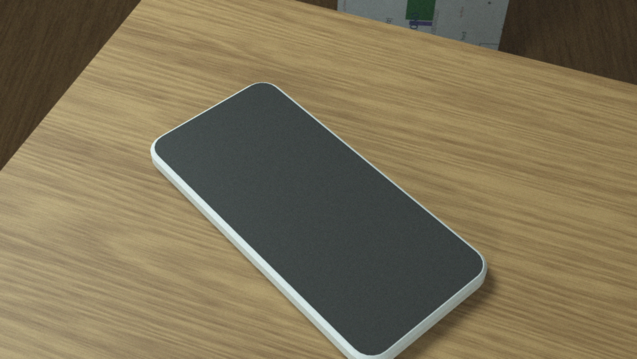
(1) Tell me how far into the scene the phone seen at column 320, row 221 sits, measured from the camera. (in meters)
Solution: Around 0.362m
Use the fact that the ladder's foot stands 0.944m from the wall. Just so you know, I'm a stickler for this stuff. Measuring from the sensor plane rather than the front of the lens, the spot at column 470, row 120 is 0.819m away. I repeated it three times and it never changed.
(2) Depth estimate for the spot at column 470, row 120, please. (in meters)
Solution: 0.819m
